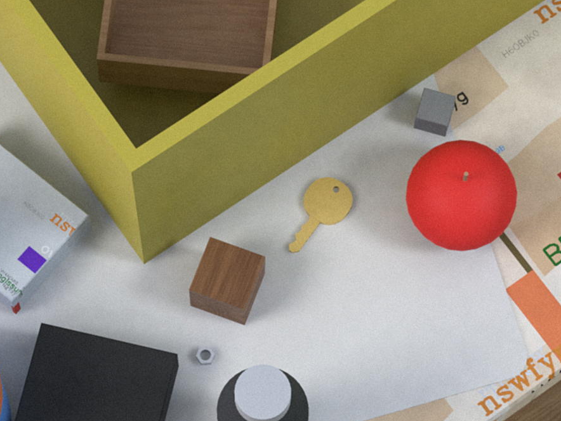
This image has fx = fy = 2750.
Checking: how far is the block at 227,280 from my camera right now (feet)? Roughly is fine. 5
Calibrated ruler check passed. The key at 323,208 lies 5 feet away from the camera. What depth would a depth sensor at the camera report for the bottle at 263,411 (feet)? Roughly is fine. 4
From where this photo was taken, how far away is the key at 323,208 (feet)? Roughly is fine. 5
